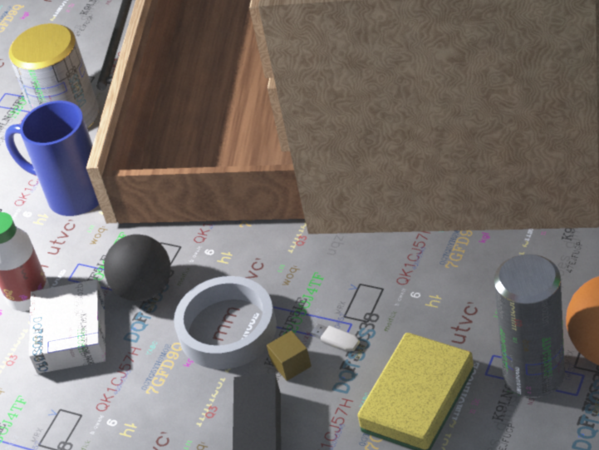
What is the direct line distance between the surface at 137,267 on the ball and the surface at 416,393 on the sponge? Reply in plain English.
I get 0.3 m.
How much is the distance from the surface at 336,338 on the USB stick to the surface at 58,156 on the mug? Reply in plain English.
I'd say 0.35 m.
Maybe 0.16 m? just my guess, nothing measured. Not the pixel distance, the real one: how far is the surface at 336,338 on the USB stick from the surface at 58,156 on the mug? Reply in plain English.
They're about 0.35 m apart.
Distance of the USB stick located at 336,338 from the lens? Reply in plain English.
I'd say 1.37 m.
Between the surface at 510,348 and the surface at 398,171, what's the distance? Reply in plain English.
~0.22 m
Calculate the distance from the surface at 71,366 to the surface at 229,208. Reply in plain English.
I'd say 0.23 m.
